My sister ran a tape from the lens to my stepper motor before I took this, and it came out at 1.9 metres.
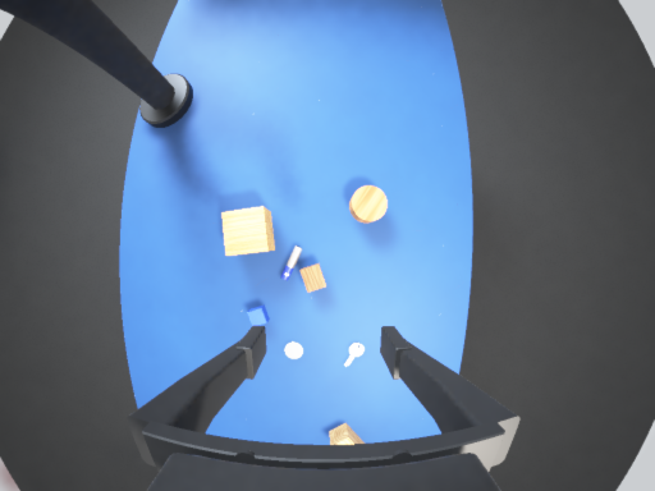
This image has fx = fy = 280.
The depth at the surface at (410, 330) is 0.352 metres.
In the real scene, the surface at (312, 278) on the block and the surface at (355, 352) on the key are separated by 0.118 metres, point to point.
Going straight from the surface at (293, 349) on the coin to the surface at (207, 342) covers 0.121 metres.
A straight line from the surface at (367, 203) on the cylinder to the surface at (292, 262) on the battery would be 0.116 metres long.
